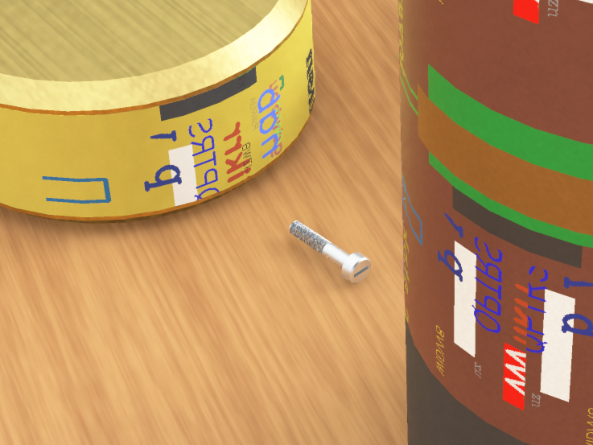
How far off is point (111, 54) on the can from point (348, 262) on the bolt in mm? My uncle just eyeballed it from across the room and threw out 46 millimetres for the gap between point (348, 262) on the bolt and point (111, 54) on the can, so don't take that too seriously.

~62 millimetres.

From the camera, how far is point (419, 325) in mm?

~270 millimetres.

